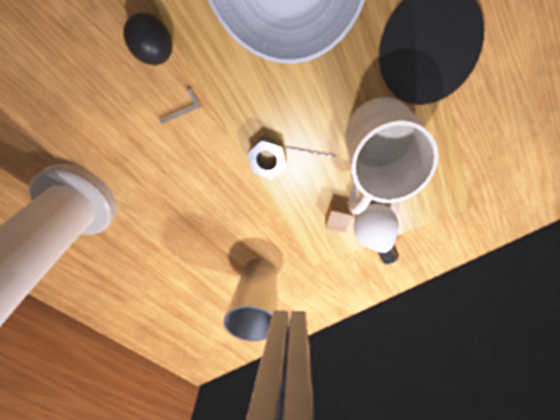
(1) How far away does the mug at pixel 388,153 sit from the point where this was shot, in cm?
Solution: 38.1 centimetres.
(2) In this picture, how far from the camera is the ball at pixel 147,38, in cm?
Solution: 31.8 centimetres.
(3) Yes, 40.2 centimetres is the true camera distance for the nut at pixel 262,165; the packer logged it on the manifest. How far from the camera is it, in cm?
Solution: 40.2 centimetres.
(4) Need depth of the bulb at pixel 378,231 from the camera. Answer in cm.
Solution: 38.3 centimetres.
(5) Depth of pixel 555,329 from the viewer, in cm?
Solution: 155.3 centimetres.
